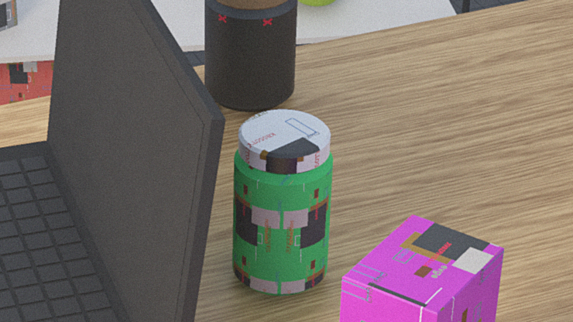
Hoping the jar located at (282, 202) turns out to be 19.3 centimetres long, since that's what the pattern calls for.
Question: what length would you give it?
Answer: roughly 11.7 centimetres

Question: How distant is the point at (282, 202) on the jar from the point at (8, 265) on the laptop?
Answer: roughly 18.6 centimetres

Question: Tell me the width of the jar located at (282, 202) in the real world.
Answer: roughly 6 centimetres

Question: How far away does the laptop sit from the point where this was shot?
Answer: roughly 114.6 centimetres

